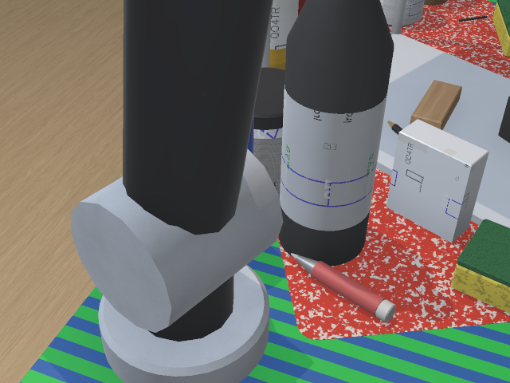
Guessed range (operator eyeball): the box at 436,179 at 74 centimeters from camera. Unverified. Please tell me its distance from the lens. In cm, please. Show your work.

True size ≈ 7.5 cm
Endpoints: (394, 162), (476, 199)
Size in the image = √((476 - 394)² + (199 - 162)²) = 90 px
Focal length ≈ 700 px
Depth = focal length × true size / size in the image = 700 × 7.5 / 90 = 58.3 cm
